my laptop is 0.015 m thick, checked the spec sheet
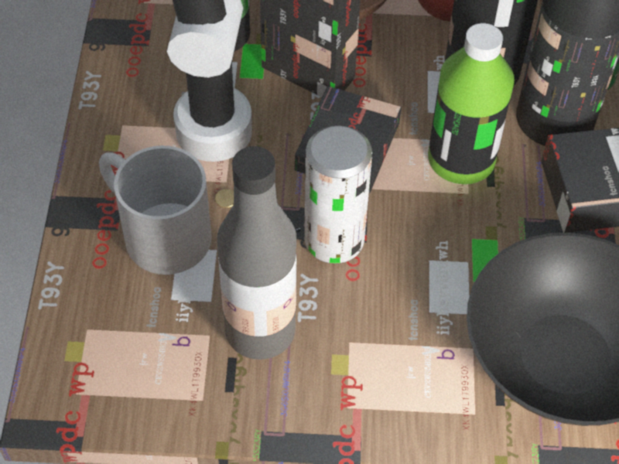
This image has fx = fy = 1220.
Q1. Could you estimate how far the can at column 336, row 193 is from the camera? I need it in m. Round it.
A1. The scene depth at the can at column 336, row 193 is 0.98 m.

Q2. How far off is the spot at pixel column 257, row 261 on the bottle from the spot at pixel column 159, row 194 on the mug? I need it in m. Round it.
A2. The 3D distance between the spot at pixel column 159, row 194 on the mug and the spot at pixel column 257, row 261 on the bottle comes to 0.22 m.

